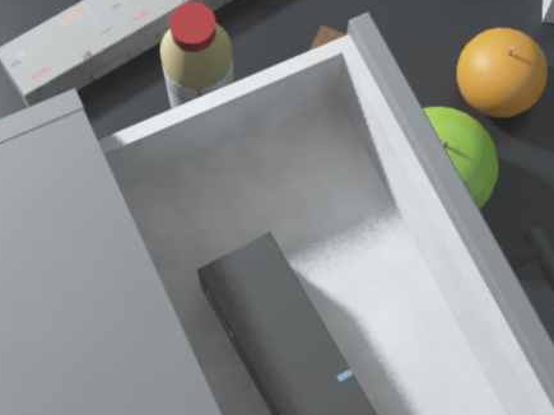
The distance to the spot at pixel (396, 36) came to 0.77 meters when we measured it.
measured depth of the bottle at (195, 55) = 0.66 meters
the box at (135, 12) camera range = 0.74 meters
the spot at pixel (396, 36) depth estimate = 0.77 meters
